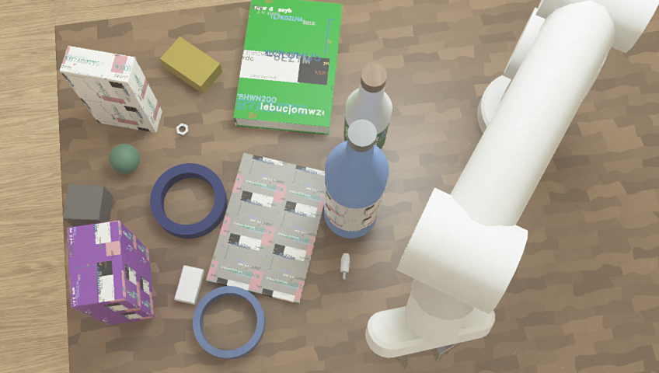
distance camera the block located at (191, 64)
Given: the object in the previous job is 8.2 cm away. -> Looks like 108 cm.
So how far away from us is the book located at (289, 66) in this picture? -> The book located at (289, 66) sits about 107.6 cm away.
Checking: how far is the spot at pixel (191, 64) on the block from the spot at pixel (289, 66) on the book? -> Around 14.5 cm, point to point.
